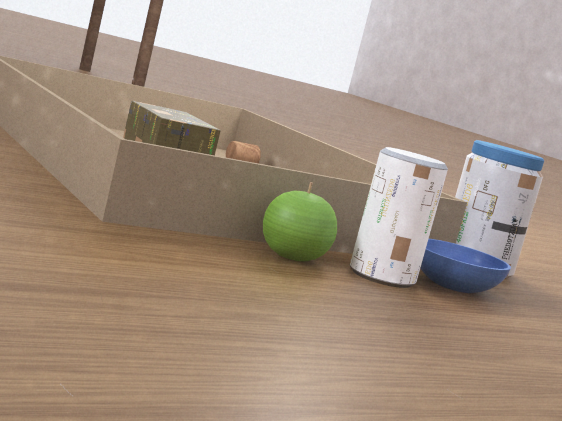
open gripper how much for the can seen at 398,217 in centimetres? 6.4 cm
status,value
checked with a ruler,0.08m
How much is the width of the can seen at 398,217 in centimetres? 8 cm
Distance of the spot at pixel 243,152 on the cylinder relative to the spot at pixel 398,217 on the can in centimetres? 68.1 cm
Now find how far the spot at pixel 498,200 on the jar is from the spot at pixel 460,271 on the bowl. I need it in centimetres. 19.4 cm
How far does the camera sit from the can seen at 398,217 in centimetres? 106.6 cm
